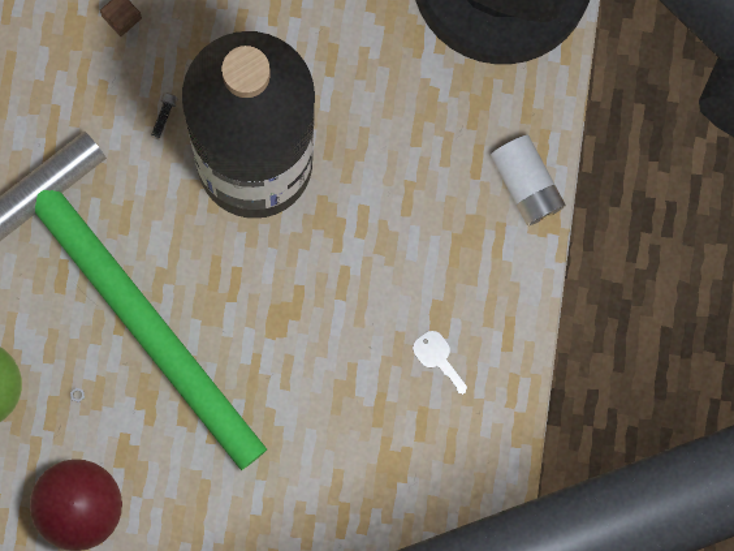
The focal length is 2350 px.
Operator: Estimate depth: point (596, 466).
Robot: approximately 2.67 meters
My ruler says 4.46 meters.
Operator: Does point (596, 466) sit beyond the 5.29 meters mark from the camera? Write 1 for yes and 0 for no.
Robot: 0
